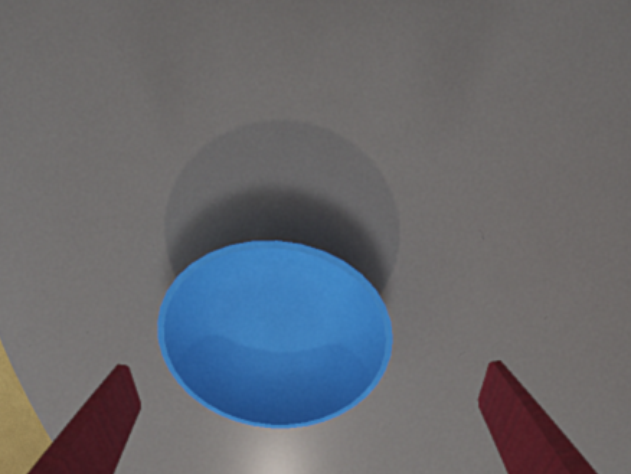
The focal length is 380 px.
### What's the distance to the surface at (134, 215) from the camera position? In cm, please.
16.1 centimetres

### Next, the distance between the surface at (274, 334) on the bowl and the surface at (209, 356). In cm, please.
3.5 centimetres

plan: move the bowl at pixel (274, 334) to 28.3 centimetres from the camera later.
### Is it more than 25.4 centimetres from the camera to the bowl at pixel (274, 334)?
no

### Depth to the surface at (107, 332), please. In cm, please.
18.3 centimetres

